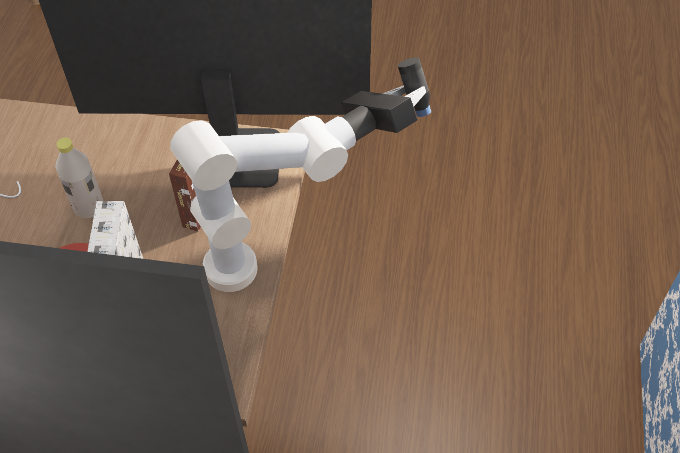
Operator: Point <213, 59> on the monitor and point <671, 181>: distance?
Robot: about 195 centimetres
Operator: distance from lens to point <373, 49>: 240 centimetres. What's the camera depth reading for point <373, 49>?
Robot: 240 centimetres
